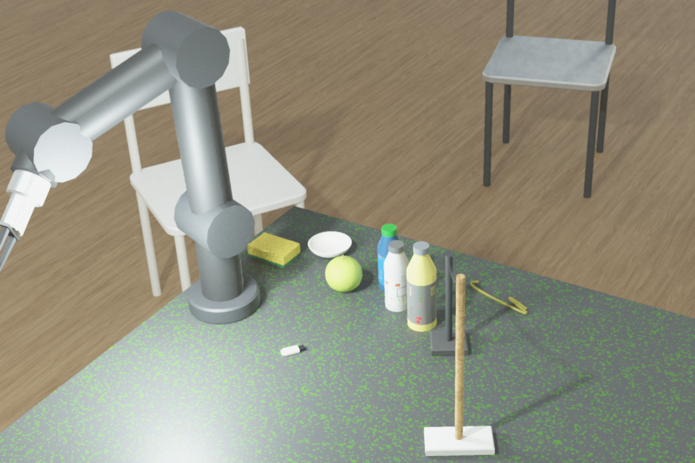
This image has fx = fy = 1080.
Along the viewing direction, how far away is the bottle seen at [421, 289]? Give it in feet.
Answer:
around 6.7 feet
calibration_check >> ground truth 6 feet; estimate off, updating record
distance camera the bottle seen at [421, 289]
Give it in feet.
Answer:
6 feet
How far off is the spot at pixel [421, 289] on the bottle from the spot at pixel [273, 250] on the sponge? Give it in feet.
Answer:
around 1.2 feet
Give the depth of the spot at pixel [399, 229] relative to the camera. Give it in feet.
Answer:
around 11.5 feet
